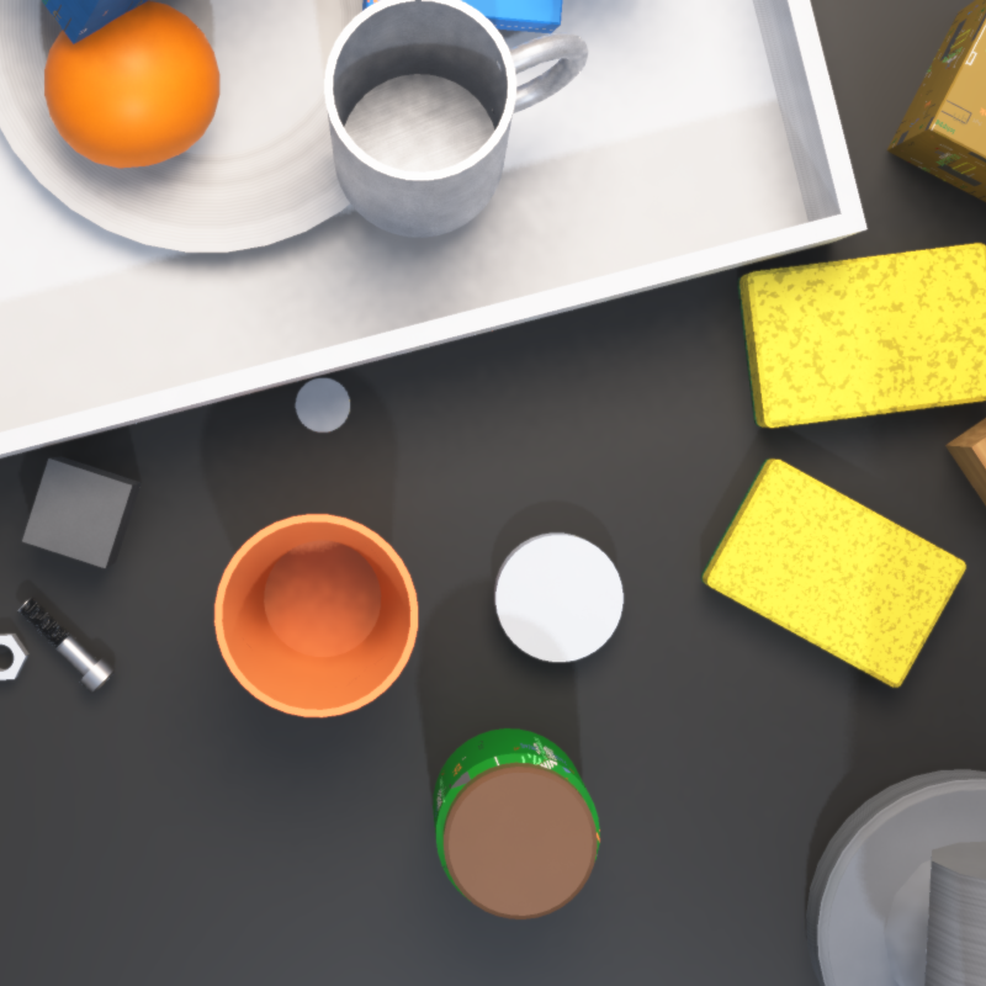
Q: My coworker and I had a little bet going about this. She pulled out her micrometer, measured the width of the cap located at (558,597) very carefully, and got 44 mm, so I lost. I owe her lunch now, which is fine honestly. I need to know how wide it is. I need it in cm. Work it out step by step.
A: Real span = 4.4 cm (as stated)
So the width is 4.4 cm.
